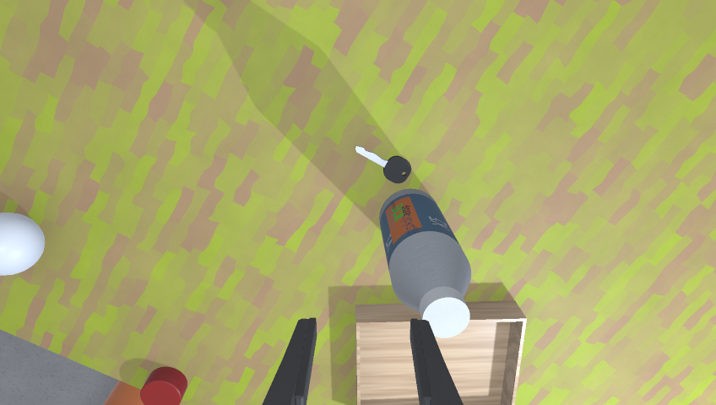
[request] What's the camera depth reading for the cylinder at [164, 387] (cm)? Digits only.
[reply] 47.7
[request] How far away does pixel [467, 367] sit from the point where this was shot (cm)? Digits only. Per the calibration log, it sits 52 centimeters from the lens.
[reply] 52
